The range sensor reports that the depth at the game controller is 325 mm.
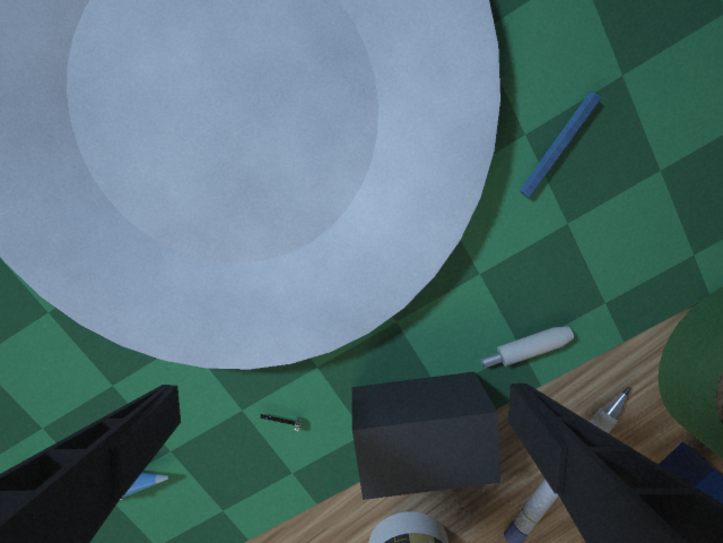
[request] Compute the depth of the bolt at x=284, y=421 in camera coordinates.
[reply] 232 mm
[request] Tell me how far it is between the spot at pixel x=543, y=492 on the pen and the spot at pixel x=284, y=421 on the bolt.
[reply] 157 mm
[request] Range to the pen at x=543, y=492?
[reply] 247 mm
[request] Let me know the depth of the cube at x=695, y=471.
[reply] 235 mm
